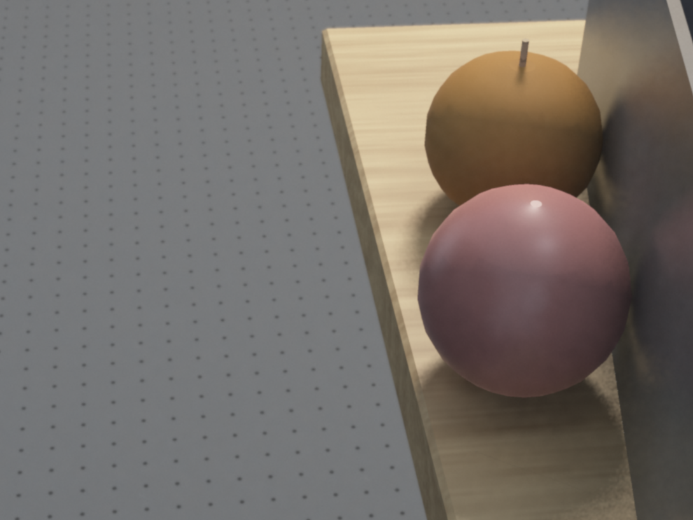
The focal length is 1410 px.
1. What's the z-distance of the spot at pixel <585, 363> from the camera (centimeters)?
42.5
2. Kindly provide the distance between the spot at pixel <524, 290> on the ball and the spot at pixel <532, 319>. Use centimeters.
0.9
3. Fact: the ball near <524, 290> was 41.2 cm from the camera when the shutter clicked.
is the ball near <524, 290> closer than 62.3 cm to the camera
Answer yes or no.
Yes
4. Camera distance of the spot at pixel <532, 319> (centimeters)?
41.3
